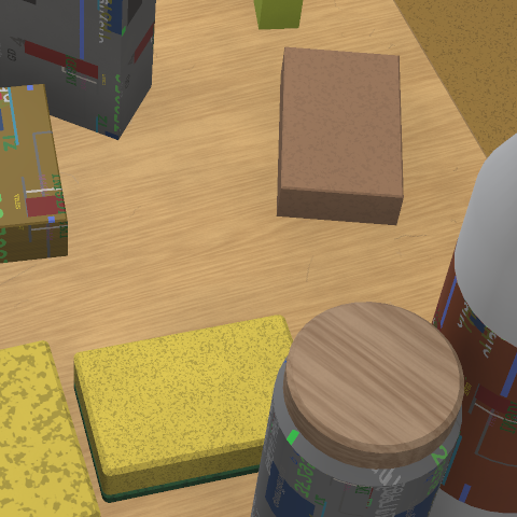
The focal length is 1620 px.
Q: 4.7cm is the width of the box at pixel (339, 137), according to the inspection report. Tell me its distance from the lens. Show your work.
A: Real size ≈ 4.7 cm (your figure)
Edge pixels: (279, 134), (401, 137)
Apparent size = √((401 − 279)² + (137 − 134)²) = 122 px
Depth = focal length × real size / apparent size = 1620 × 4.7 / 122 = 62.4 cm
